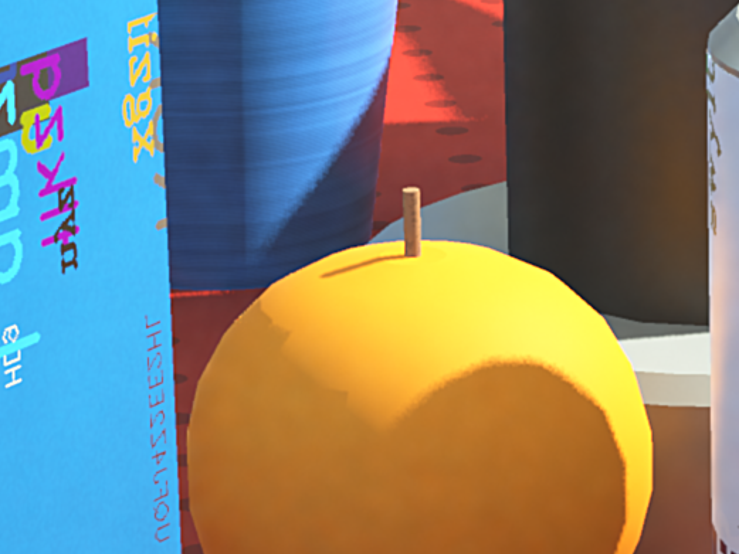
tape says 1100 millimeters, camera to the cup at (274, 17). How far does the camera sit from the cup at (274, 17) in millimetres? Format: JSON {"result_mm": 1100}
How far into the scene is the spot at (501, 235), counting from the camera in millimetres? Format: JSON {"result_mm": 1012}
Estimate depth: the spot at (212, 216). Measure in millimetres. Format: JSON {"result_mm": 1117}
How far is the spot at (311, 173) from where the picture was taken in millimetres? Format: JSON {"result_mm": 1119}
